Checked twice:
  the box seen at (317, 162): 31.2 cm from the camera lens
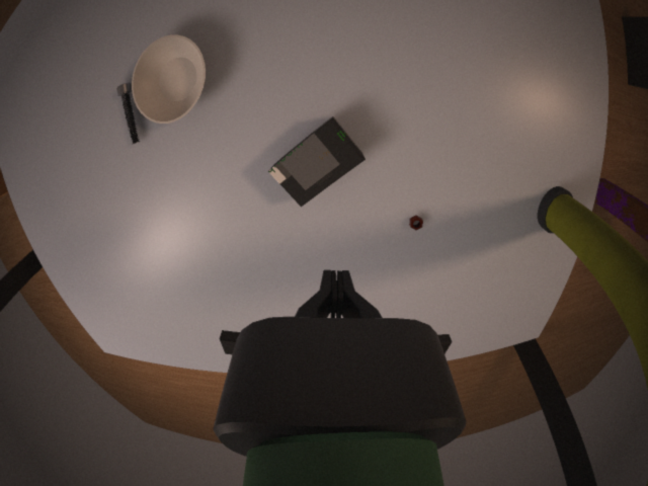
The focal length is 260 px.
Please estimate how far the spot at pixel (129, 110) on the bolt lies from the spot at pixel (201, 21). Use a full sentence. The Euclidean distance from the spot at pixel (129, 110) on the bolt to the spot at pixel (201, 21) measures 17.3 cm.
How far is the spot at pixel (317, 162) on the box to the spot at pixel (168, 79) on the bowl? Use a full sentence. A straight line from the spot at pixel (317, 162) on the box to the spot at pixel (168, 79) on the bowl would be 25.7 cm long.
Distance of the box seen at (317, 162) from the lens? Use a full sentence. Measured from the camera, the box seen at (317, 162) is 31.2 cm away.
